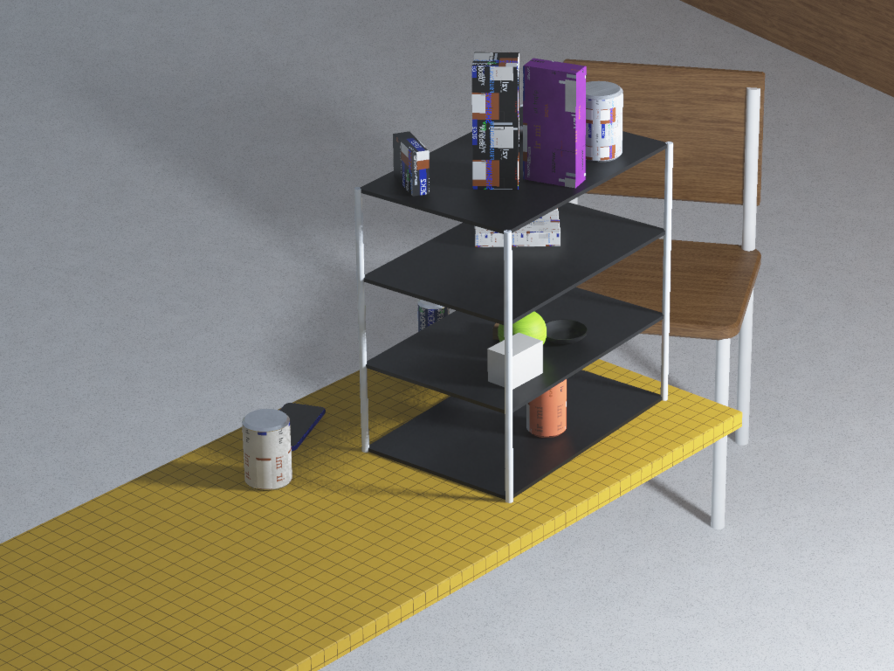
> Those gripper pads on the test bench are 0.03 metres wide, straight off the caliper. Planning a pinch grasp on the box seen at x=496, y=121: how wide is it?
0.07 metres
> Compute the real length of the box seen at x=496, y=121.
0.21 metres
